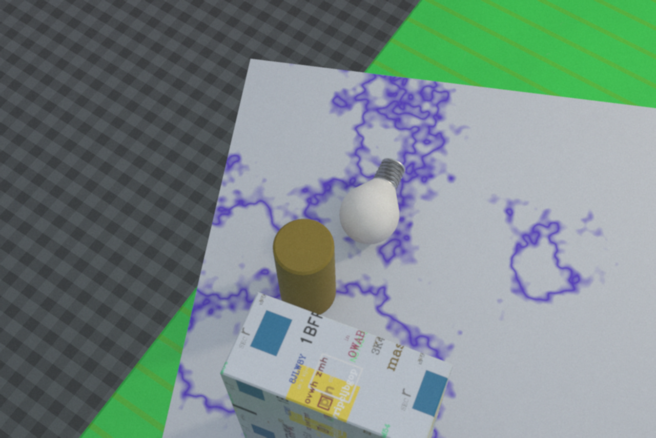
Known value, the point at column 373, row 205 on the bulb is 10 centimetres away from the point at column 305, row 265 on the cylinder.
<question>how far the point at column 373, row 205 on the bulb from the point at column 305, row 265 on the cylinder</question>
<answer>It comes to 10 centimetres.</answer>
